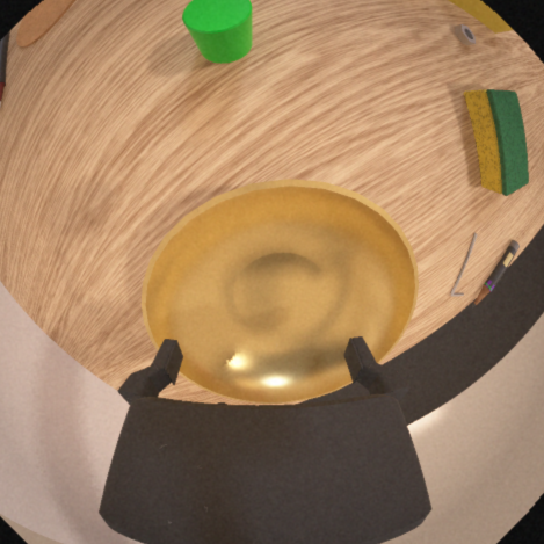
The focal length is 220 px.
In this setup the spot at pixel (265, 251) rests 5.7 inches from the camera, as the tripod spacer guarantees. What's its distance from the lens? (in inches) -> 5.7
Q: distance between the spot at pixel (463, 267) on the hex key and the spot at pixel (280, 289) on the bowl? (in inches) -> 7.6
